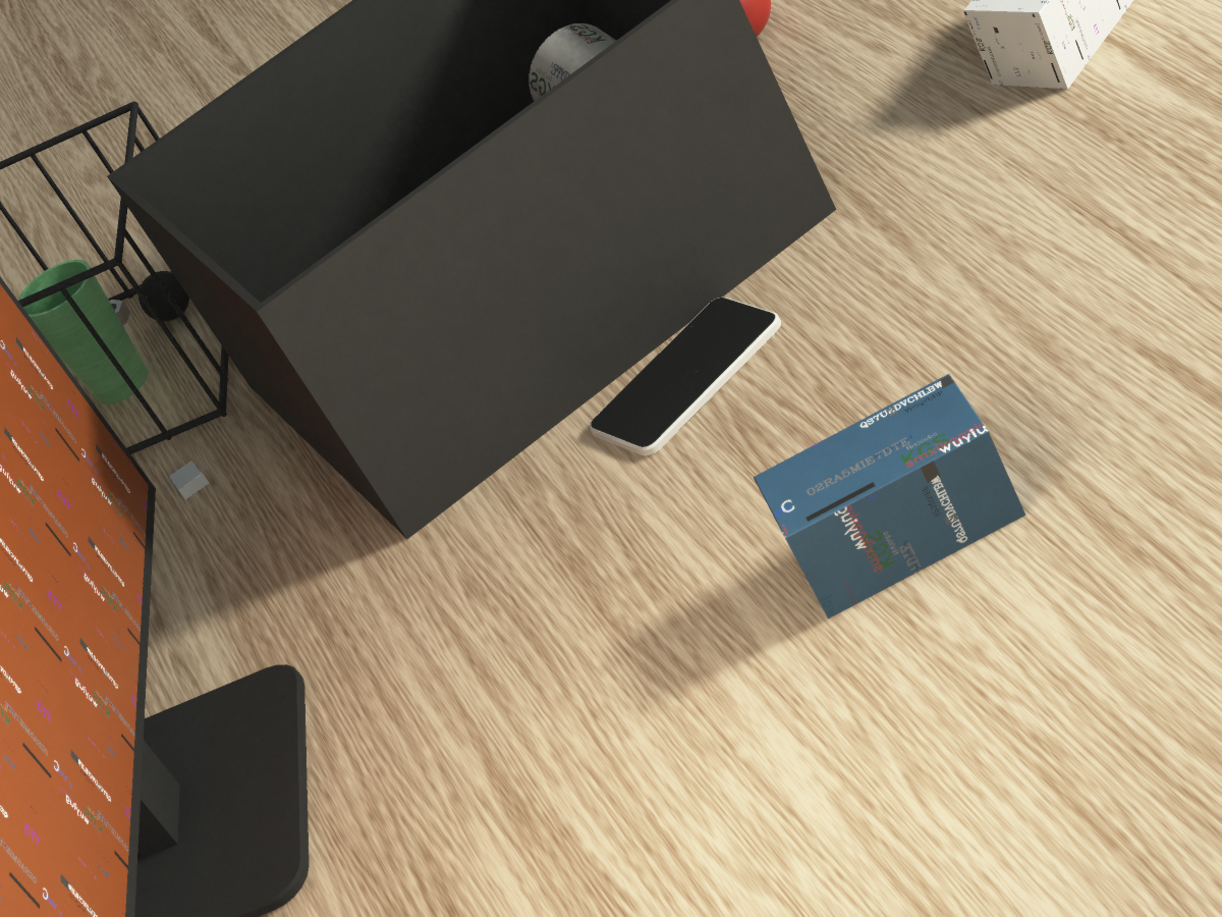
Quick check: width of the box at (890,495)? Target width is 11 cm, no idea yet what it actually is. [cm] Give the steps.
Distance ≈ 152.9 cm
Edge pixels: (790, 548), (992, 441)
Apparent size = √((992 - 790)² + (548 - 441)²) = 229 px
Focal length ≈ 2550 px
Real size = distance × apparent size / focal length = 152.9 × 229 / 2550 = 13.7 cm
